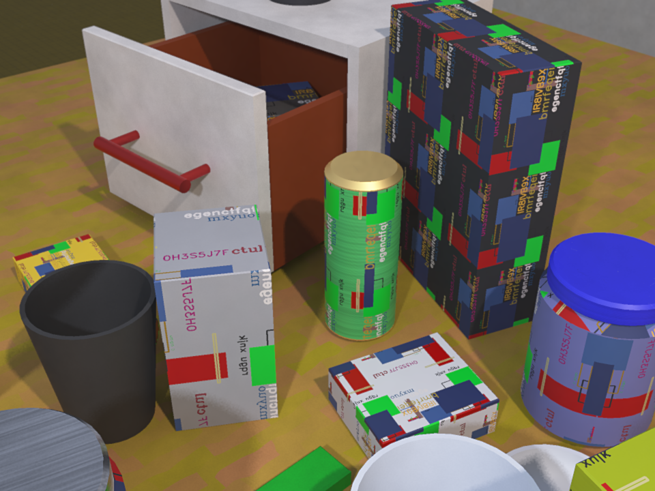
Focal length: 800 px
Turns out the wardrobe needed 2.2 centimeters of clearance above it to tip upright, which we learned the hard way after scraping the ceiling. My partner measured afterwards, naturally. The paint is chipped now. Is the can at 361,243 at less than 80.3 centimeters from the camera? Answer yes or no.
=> yes
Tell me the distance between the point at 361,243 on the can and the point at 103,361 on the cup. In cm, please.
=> 18.3
